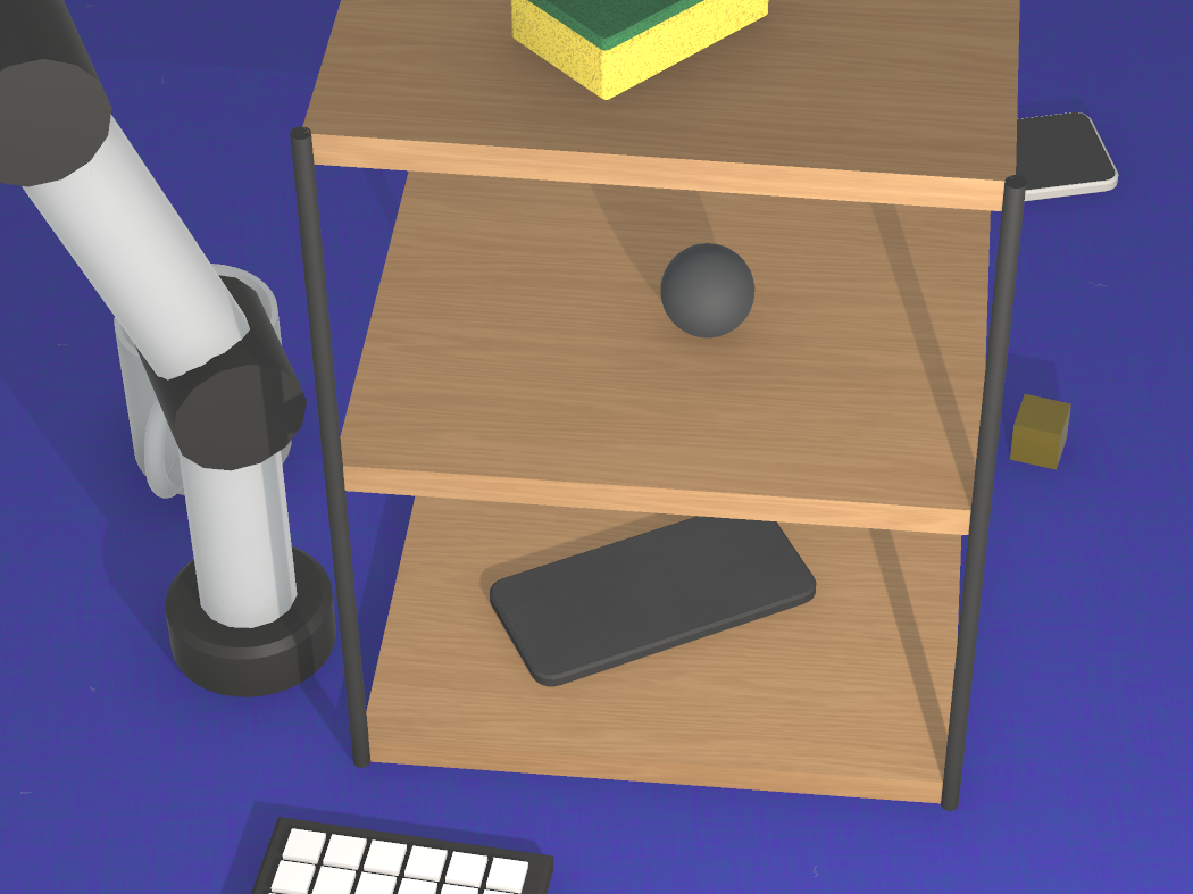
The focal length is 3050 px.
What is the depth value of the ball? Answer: around 136 cm
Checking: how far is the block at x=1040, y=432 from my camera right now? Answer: around 161 cm
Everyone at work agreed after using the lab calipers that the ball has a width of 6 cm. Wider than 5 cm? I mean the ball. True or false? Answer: true
